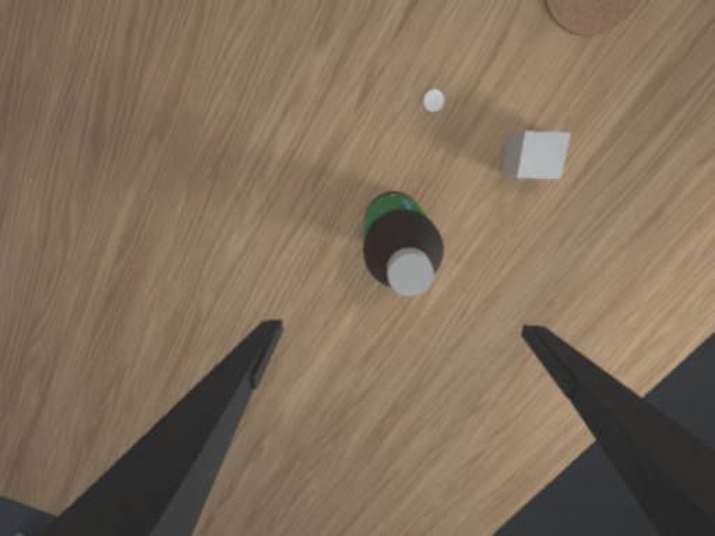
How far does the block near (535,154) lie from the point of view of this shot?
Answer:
12.5 in
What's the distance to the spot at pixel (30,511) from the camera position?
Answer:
62.3 in
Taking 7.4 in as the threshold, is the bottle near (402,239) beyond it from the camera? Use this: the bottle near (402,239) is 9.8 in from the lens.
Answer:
yes
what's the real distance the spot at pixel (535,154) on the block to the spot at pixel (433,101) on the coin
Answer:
4.2 in
